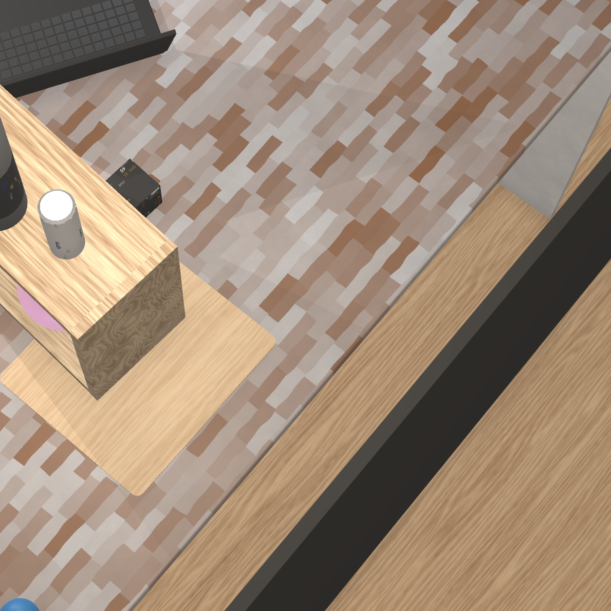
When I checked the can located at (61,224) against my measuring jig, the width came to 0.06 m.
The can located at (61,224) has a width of 0.06 m.
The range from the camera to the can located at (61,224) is 2.32 m.
